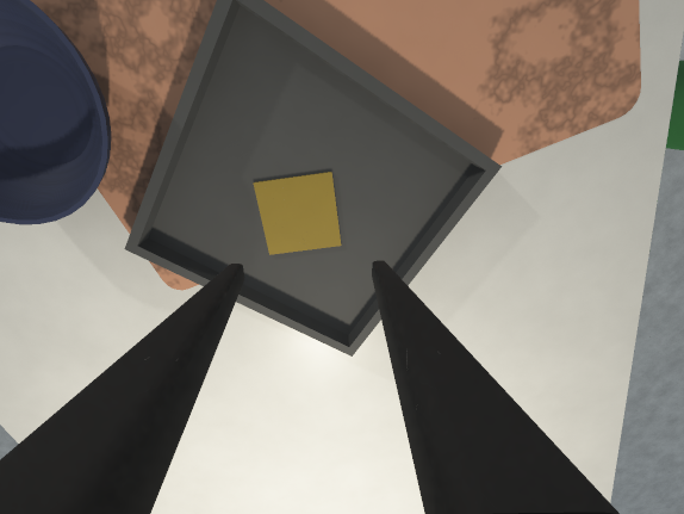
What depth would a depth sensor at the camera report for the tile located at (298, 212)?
9.7 inches

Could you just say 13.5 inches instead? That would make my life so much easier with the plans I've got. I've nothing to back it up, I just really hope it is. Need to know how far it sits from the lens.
9.7 inches

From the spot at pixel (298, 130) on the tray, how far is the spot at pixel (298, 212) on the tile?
2.2 inches

